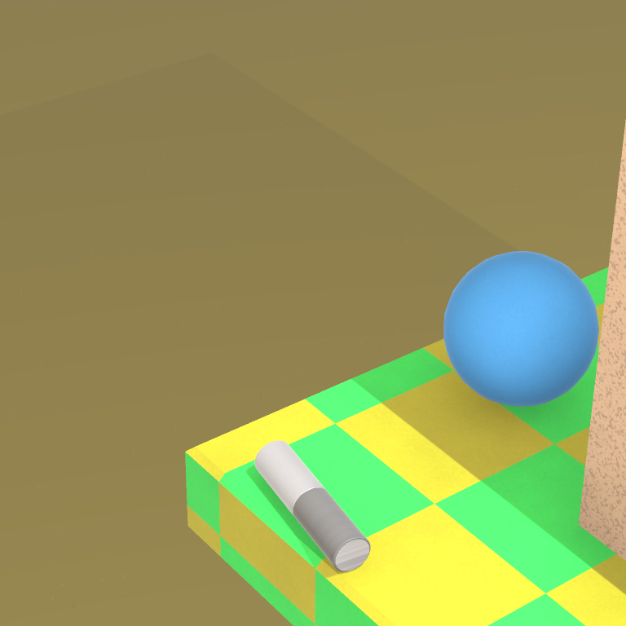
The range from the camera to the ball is 486 mm.
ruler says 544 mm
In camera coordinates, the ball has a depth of 544 mm.
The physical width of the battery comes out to 11 mm.
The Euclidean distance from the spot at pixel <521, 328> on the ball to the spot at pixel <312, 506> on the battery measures 83 mm.
